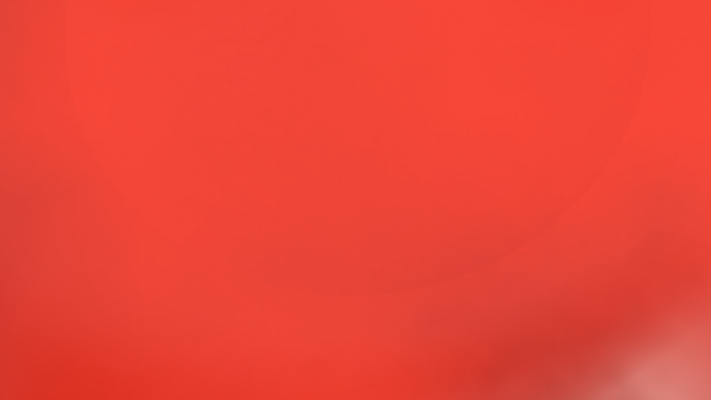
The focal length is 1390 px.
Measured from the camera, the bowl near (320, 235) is 184 millimetres away.
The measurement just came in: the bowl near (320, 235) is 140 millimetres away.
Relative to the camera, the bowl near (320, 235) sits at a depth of 140 millimetres.
